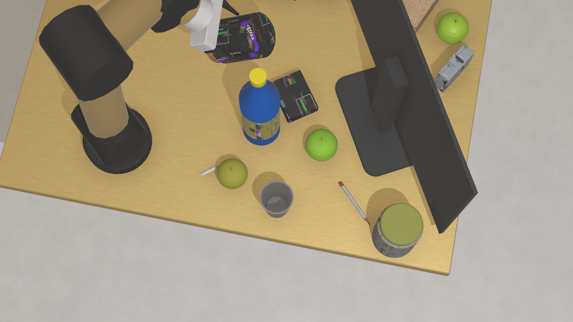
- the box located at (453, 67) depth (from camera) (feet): 6.2
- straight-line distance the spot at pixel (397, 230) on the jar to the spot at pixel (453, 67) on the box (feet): 1.2
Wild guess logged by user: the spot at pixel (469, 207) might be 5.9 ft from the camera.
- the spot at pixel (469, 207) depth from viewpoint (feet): 8.6
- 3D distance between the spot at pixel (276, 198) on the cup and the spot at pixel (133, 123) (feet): 1.1
